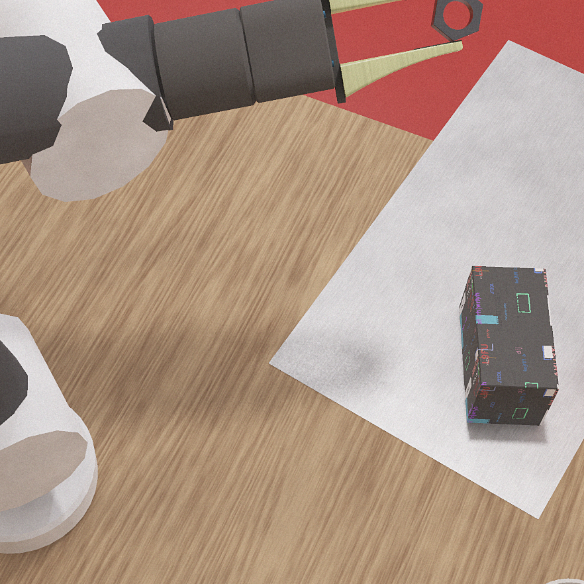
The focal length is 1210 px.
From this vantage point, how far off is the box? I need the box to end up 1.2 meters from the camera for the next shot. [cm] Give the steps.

True span ≈ 8.6 cm
Edge pixels: (462, 348), (553, 342)
Span in pixels = √((553 − 462)² + (348 − 342)²) = 91 px
Depth = focal length × true span / span in pixels = 1210 × 8.6 / 91 = 114.4 cm
